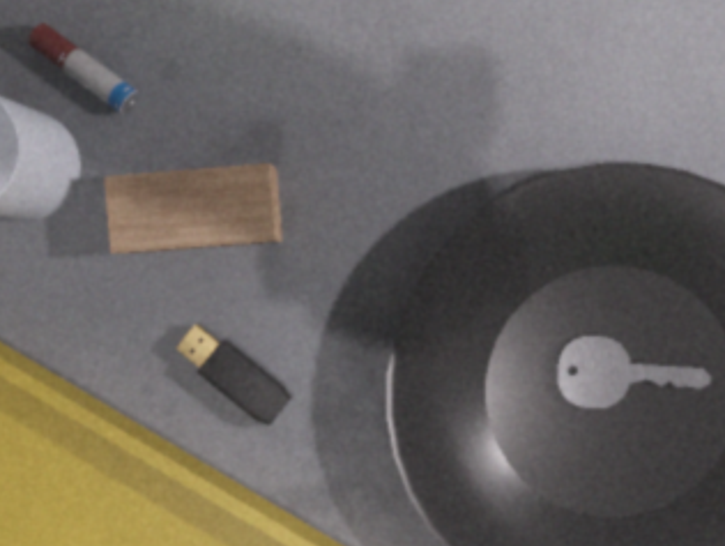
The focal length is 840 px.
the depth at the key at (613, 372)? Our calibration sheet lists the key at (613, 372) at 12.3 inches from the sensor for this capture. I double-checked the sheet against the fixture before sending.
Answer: 12.3 inches.
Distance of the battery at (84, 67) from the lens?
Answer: 12.8 inches.
